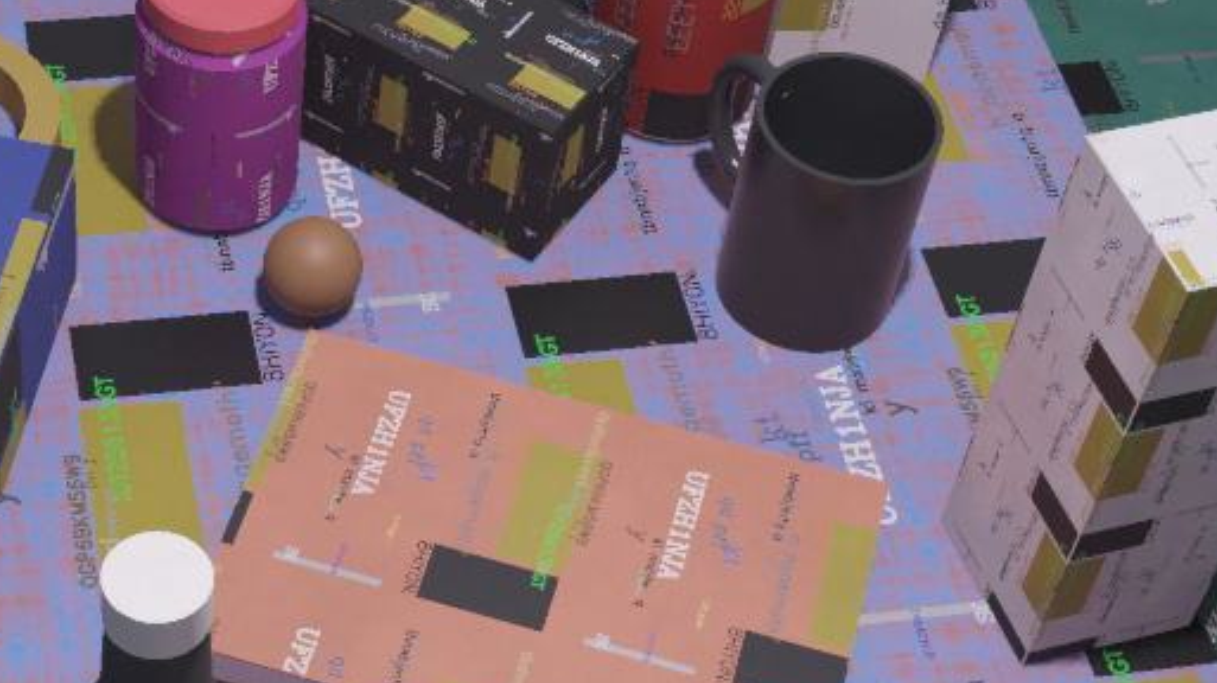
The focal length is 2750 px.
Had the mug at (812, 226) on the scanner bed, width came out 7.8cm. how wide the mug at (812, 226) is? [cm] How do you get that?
Real size ≈ 7.8 cm (from the question)
No estimate is needed, so the answer is 7.8 cm.
